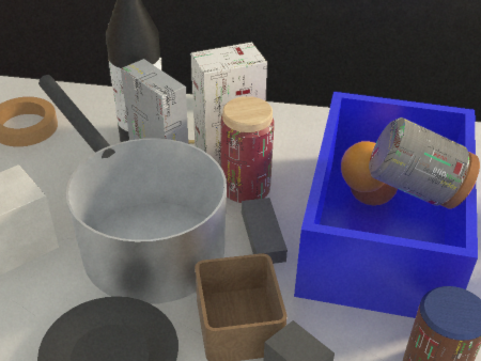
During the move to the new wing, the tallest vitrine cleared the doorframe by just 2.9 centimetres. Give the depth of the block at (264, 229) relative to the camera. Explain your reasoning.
Actual size ~ 4.7 cm
Endpoints: (247, 236), (279, 226)
Size in the image = sqrt((279 - 247)**2 + (236 - 226)**2) = 34 px
Focal length ~ 690 px
Distance from the camera = focal length * actual size / size in the image = 690 * 4.7 / 34 = 95.4 cm
